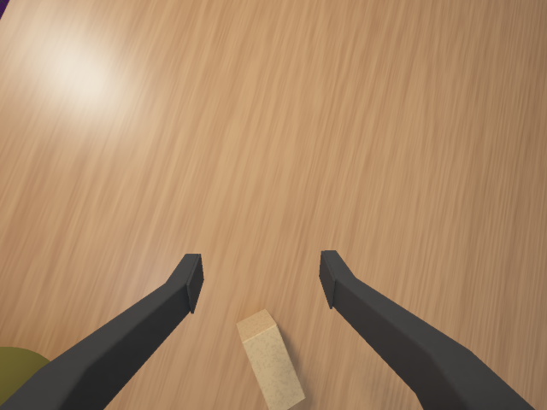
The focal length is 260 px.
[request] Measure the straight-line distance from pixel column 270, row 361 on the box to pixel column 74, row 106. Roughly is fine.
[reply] 26 centimeters
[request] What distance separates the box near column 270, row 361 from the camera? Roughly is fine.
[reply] 20 centimeters
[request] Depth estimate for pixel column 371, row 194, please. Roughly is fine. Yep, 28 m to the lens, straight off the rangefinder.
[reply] About 28 centimeters, going by the photo. Is 28 m a typo?
